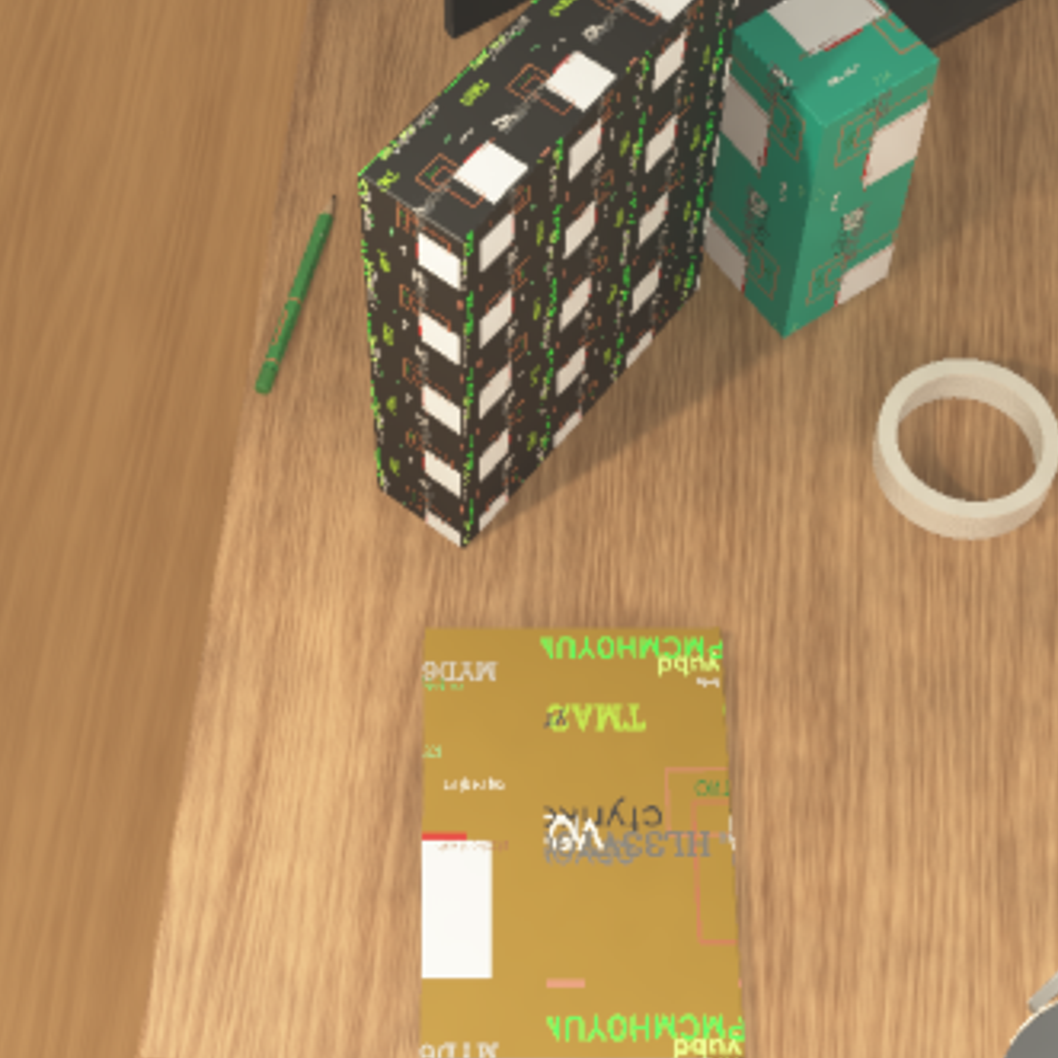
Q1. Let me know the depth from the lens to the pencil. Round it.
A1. 1.4m

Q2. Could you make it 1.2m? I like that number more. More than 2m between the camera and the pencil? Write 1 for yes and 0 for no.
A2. 0

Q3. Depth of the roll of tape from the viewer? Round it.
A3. 1.4m

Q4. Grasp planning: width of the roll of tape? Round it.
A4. 0.1m

